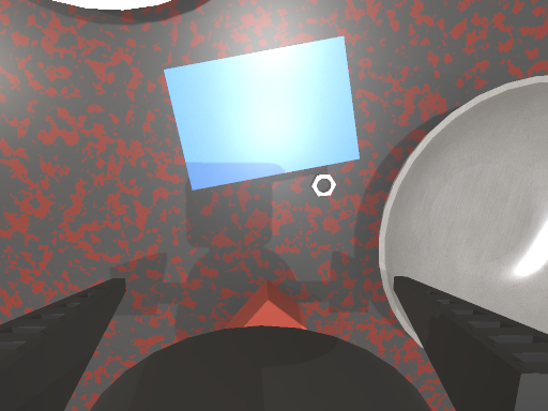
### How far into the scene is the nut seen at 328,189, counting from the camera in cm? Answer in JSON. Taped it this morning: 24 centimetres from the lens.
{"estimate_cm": 24}

